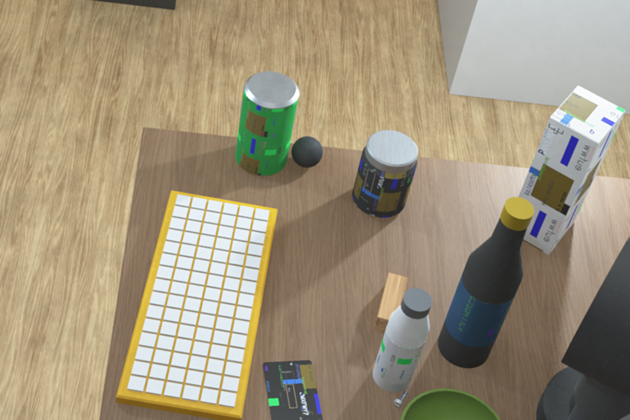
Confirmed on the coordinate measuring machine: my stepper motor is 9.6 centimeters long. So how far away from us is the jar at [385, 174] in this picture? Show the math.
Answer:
Physical size ~ 10.7 cm
Edge pixels: (375, 216), (396, 131)
Apparent size = sqrt((396 - 375)**2 + (216 - 131)**2) = 88 px
Focal length ~ 1150 px
Distance from the camera = focal length * physical size / apparent size = 1150 * 10.7 / 88 = 139.8 cm
